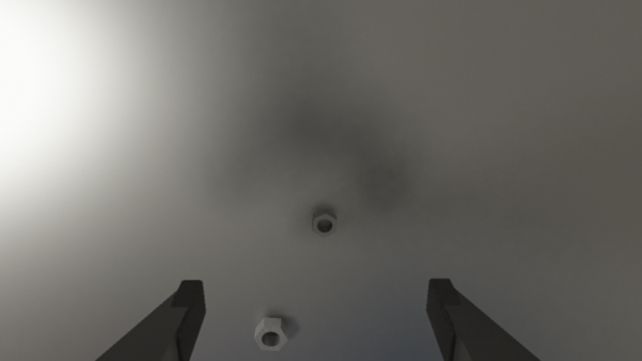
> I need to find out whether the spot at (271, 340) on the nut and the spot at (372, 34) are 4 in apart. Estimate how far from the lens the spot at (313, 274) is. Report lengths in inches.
7.8 in
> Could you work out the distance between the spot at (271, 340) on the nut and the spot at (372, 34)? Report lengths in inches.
5.4 in
